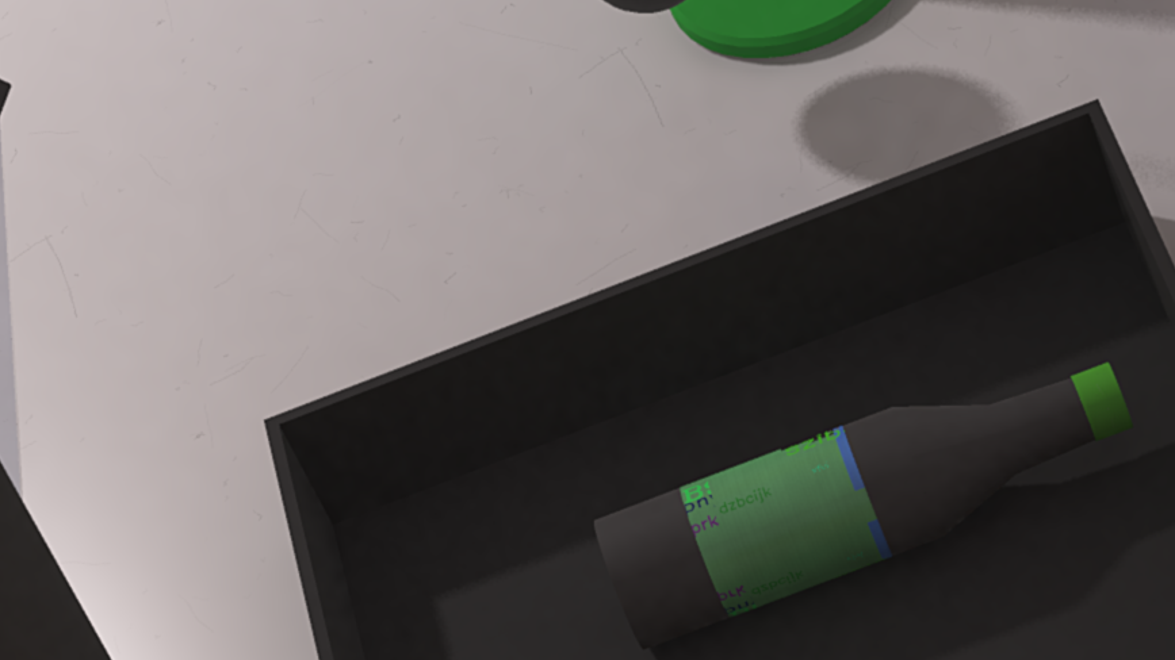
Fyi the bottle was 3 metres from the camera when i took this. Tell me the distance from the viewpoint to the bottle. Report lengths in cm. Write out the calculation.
Depth ≈ 300.0 cm (your figure)
Answer: 300.0 cm
